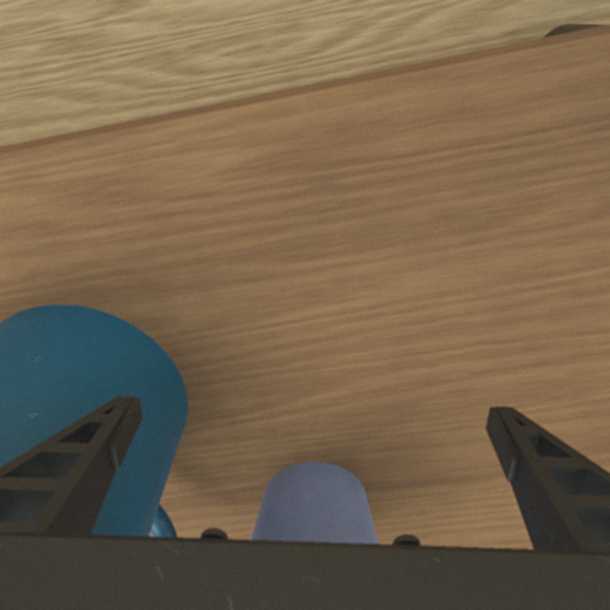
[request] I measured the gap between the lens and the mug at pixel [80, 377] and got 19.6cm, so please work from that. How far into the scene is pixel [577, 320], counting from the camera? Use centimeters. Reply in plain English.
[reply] Depth: 23.1 centimetres.
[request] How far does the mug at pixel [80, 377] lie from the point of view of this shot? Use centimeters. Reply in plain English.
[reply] That's 19.6 centimetres.
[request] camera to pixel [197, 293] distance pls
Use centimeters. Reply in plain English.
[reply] Depth: 22.9 centimetres.
